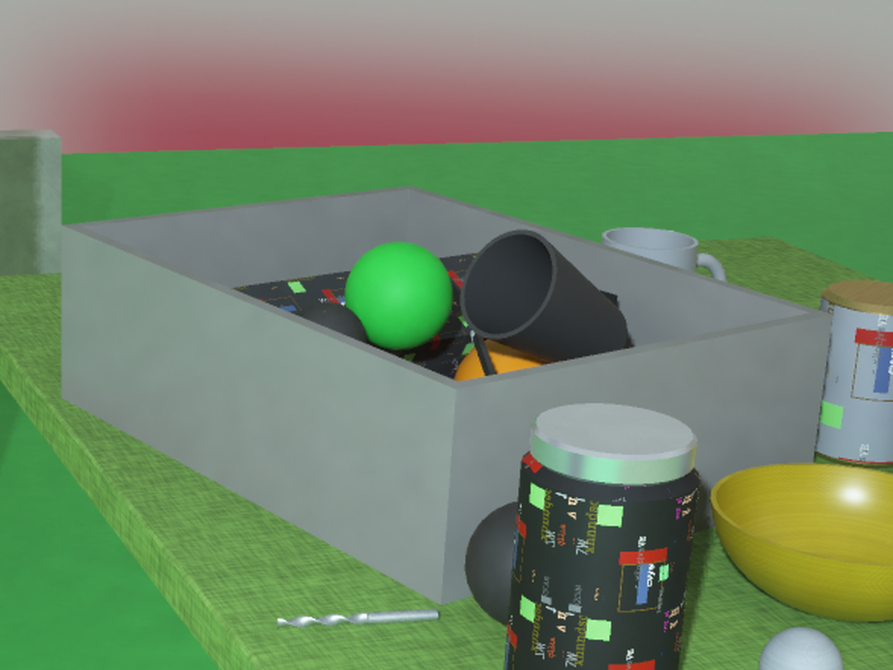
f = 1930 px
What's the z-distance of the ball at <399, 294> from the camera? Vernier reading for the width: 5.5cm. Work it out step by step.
Real span = 5.5 cm (your figure)
Opposite edges: (361, 321), (443, 266)
Span in pixels = √((443 − 361)² + (321 − 266)²) = 99 px
Depth = focal length × real span / span in pixels = 1930 × 5.5 / 99 = 107.2 cm
